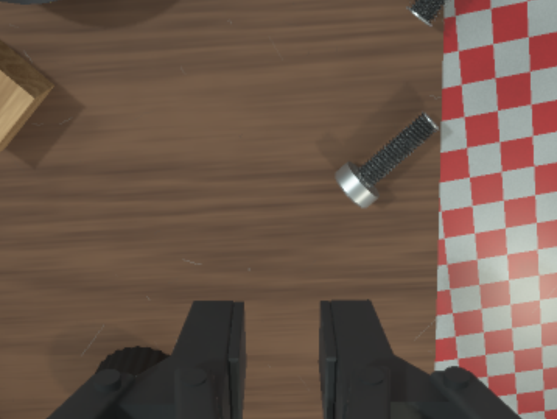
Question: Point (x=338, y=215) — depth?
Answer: about 27.8 cm

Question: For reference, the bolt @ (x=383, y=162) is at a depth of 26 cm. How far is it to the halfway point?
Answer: 13 cm

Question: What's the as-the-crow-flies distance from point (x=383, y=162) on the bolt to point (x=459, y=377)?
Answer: about 15.4 cm

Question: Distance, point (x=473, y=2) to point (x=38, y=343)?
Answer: about 24.9 cm

